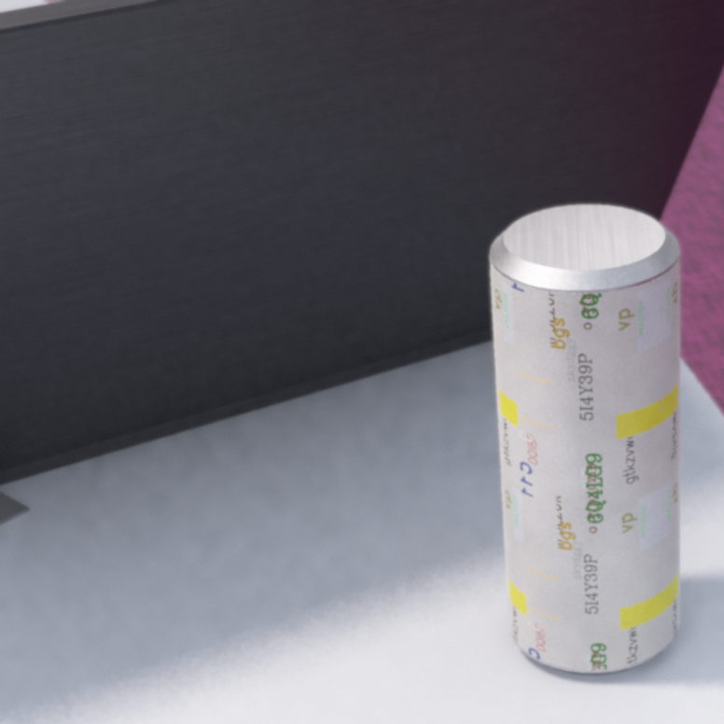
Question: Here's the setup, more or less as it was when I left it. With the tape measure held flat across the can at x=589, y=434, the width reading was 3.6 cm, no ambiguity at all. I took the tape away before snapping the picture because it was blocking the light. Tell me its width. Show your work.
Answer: Real span = 3.6 cm (from the question)
Answer: 3.6 cm
